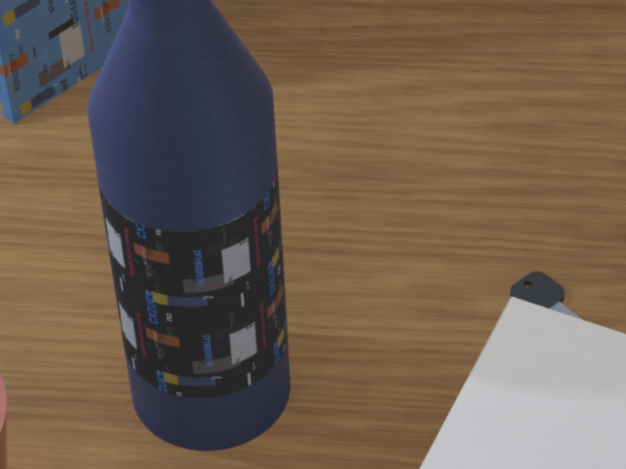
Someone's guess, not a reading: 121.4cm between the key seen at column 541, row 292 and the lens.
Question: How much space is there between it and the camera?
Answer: 96cm

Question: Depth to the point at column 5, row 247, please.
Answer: 99.6cm

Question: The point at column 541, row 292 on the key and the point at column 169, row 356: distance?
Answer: 20.5cm

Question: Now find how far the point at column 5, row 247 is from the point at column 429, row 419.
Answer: 24.1cm

